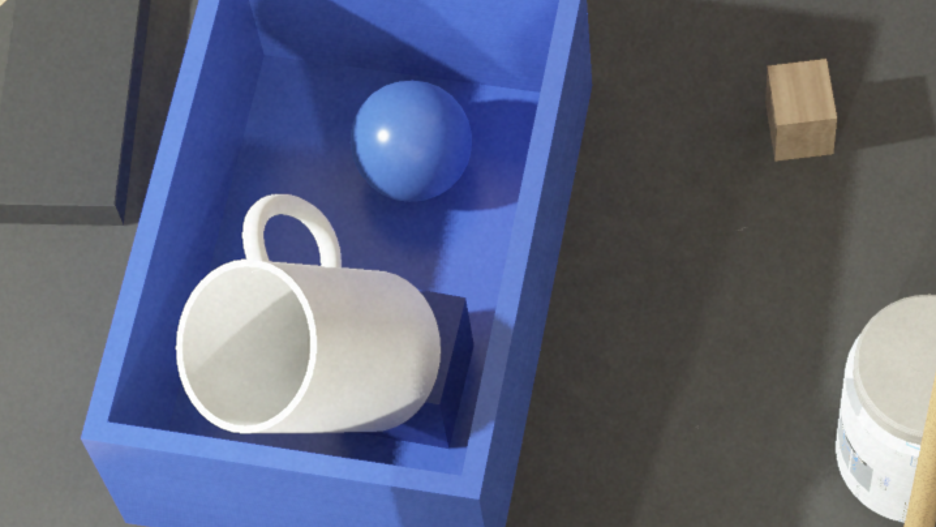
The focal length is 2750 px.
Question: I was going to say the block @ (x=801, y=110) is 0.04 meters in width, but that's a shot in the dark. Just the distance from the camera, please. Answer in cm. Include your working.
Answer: Physical size ≈ 3.6 cm
Opposite edges: (768, 114), (834, 105)
Size in the image = √((834 − 768)² + (114 − 105)²) = 67 px
Depth = focal length × physical size / size in the image = 2750 × 3.6 / 67 = 147.8 cm
